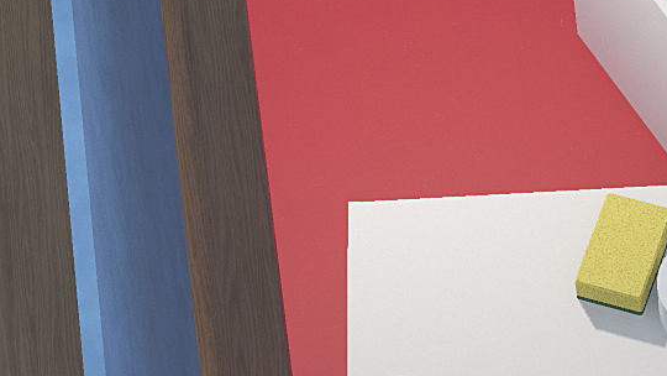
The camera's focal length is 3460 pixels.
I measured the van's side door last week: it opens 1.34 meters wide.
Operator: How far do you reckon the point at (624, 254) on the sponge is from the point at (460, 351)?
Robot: 0.17 meters
